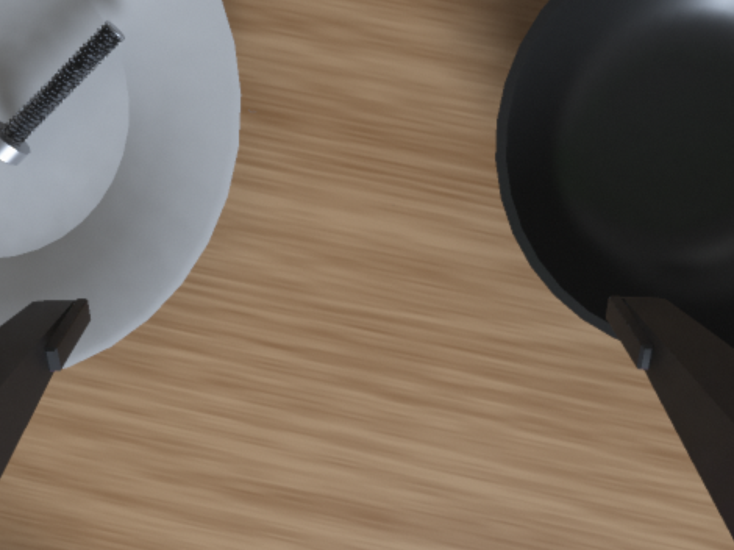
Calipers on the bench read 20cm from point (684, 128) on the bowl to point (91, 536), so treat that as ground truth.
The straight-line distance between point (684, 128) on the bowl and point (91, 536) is 20cm.
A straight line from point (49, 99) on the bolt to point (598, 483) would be 18cm long.
